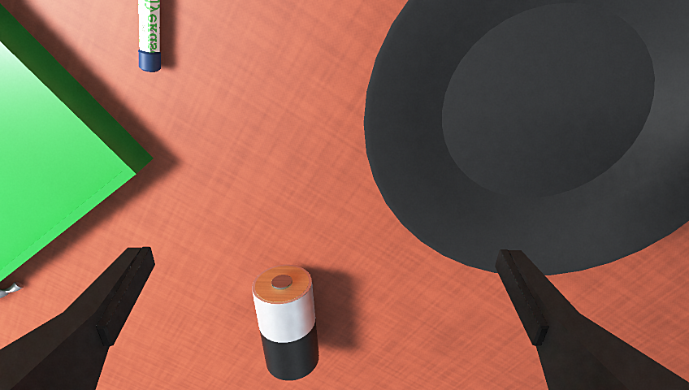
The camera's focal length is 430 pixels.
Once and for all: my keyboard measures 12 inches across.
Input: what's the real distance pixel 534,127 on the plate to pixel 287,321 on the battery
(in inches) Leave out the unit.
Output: 6.2
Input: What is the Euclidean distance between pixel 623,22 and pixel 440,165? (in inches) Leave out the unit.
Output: 3.6
